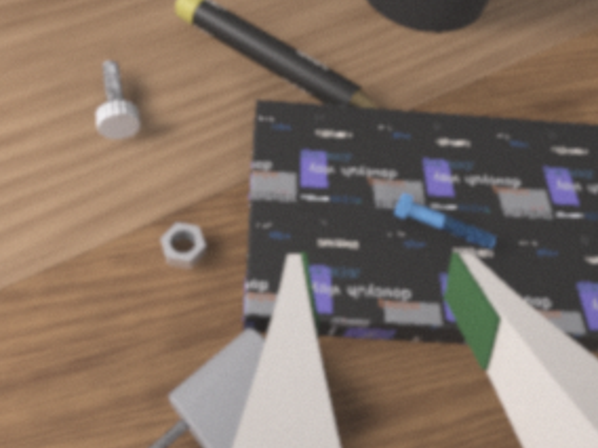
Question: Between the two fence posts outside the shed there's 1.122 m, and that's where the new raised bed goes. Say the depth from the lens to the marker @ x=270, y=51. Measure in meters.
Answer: 0.271 m

